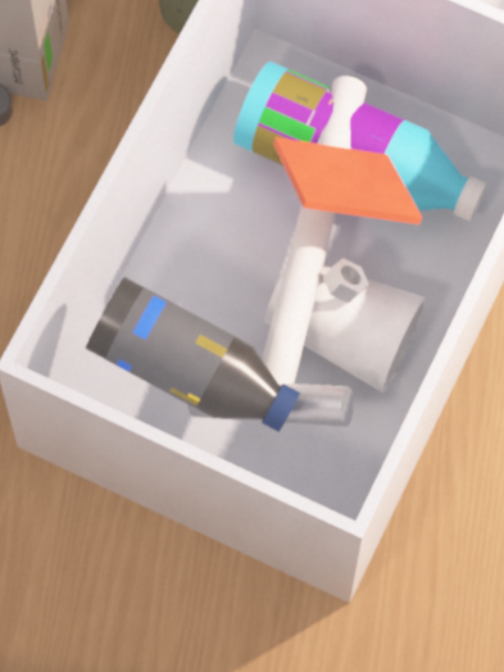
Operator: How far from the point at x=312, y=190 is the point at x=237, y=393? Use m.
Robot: 0.16 meters
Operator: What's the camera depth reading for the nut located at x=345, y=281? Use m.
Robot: 1.68 meters
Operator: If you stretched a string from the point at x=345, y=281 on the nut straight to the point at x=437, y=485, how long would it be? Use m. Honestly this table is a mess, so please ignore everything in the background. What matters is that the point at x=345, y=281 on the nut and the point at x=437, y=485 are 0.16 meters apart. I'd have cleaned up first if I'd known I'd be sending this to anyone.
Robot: 0.16 meters
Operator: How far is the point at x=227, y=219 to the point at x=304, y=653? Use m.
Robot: 0.32 meters
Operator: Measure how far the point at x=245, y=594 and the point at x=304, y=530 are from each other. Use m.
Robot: 0.13 meters
